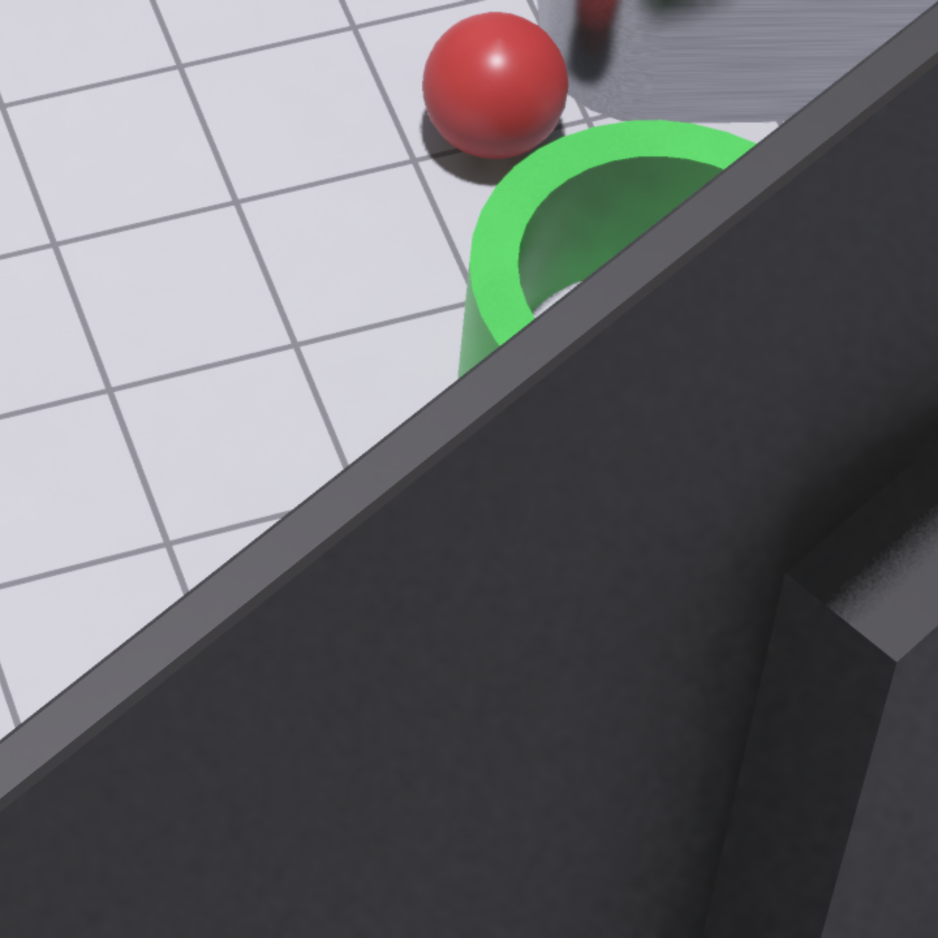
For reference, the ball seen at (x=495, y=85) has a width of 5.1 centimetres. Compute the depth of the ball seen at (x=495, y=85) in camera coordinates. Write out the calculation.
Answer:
Real size = 5.1 cm (your figure)
Edges: (430, 53), (559, 117)
Apparent size = sqrt((559 - 430)^2 + (117 - 53)^2) = 144 px
Focal length: about 3990 px
Depth = focal length * real size / apparent size = 3990 * 5.1 / 144 = 141.3 cm
